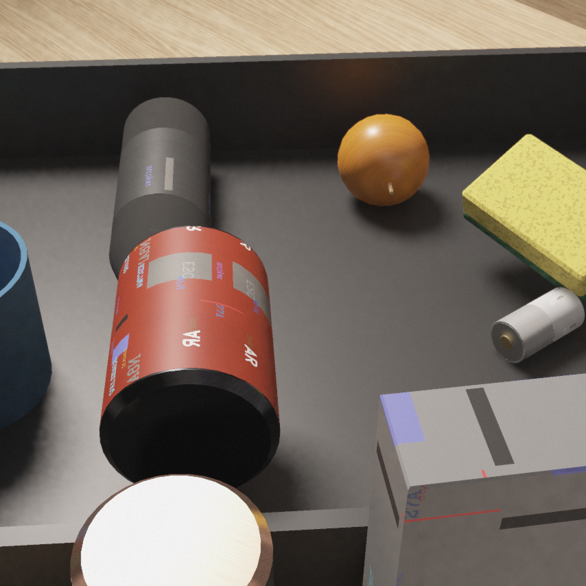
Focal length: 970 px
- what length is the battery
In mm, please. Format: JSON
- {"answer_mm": 56}
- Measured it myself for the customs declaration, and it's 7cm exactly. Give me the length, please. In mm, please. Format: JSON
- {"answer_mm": 70}
